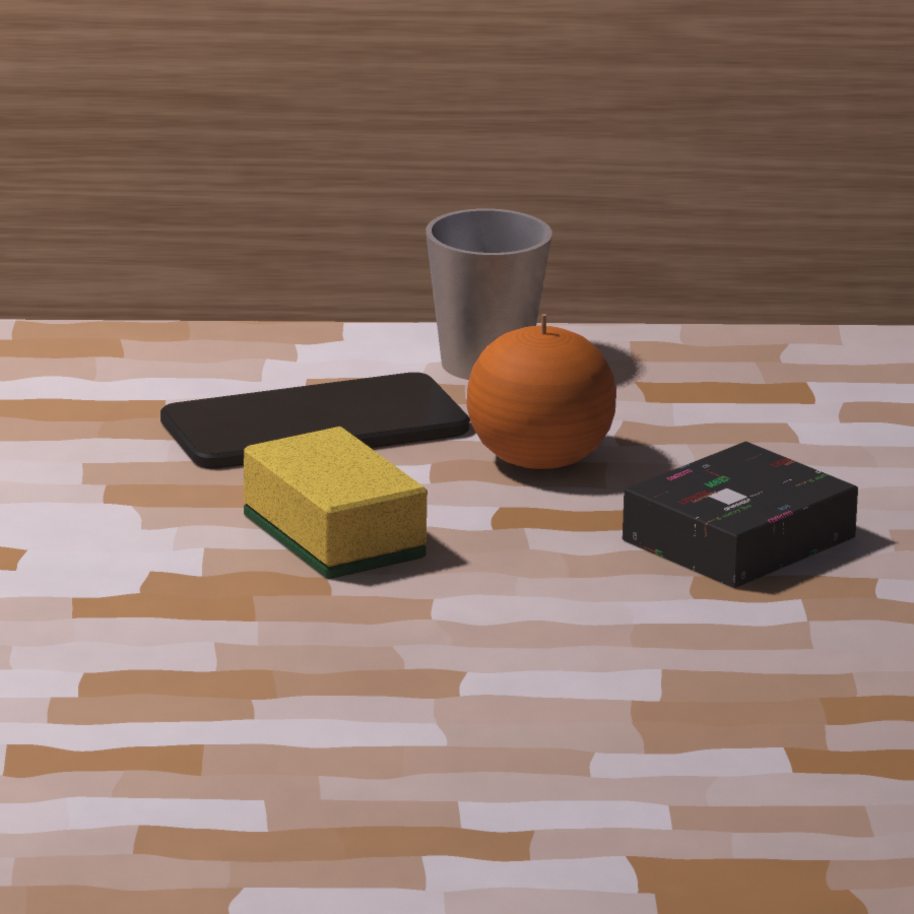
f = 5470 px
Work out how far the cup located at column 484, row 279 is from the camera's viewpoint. about 2.84 m
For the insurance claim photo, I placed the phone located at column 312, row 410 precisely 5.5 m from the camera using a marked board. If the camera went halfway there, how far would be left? 2.75 m
